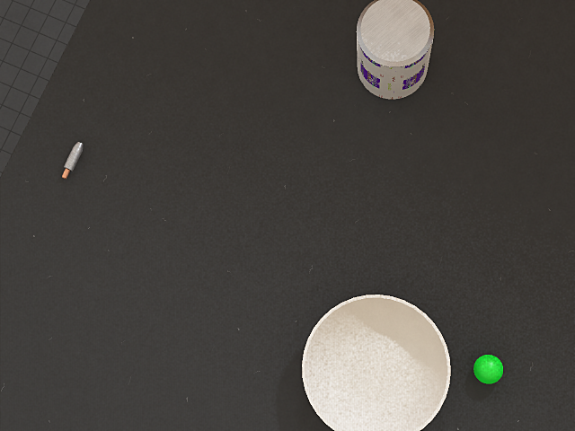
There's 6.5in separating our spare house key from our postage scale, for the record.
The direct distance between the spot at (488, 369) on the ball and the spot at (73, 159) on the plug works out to 19in.
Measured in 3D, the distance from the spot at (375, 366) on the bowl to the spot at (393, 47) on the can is 12in.
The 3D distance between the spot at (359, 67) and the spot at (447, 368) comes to 12in.
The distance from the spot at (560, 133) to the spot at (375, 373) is 12in.
